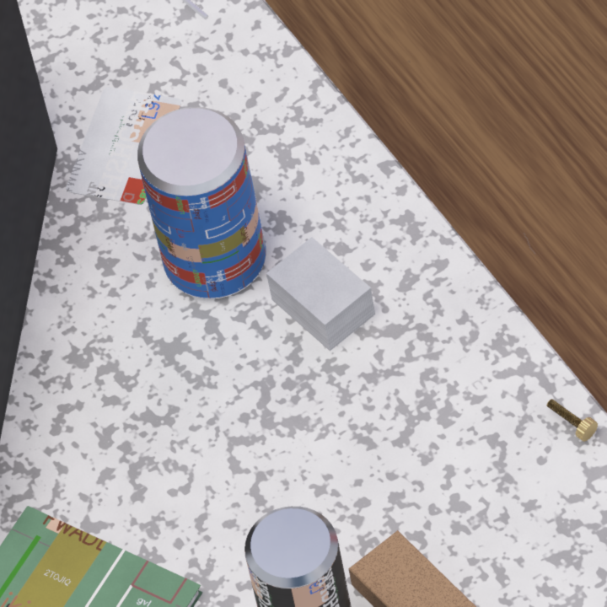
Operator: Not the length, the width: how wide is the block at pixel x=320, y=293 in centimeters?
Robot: Around 6 cm
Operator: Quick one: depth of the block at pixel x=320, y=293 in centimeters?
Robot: Around 240 cm
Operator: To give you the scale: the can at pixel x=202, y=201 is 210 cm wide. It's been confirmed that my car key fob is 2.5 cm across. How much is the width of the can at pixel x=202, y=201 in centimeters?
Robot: It looks closer to 6 cm, so I'd double-check that 210 cm.
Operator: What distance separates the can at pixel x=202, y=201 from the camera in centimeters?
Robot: Around 235 cm
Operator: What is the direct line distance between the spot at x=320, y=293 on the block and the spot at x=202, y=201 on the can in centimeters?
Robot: Around 10 cm
